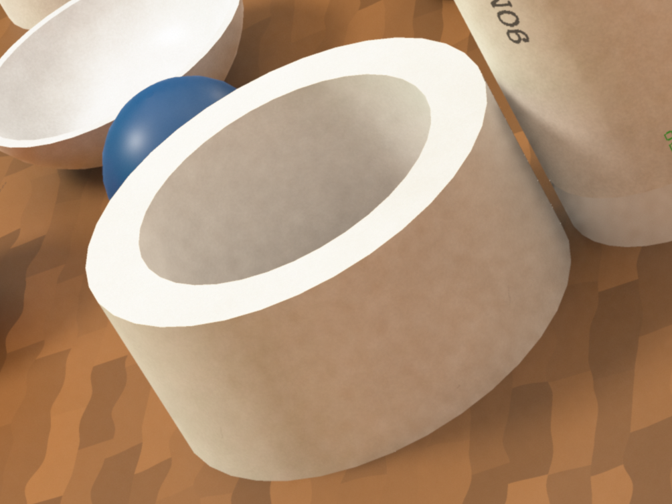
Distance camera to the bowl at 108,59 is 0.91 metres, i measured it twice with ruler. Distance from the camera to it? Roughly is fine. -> 0.91 metres.
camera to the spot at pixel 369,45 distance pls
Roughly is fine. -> About 0.75 metres.
